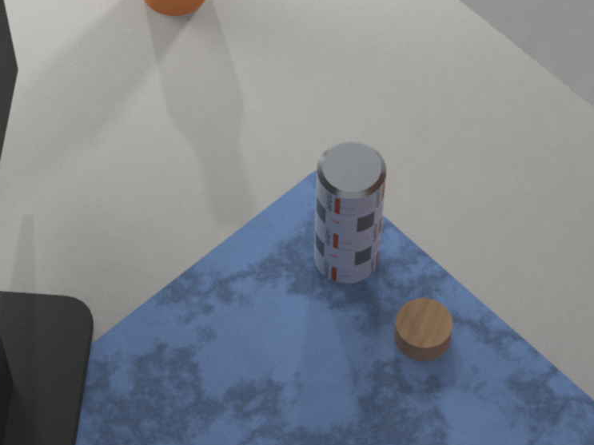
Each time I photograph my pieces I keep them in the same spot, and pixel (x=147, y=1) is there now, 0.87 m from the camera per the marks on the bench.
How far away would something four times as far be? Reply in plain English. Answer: That comes to 3.48 m.
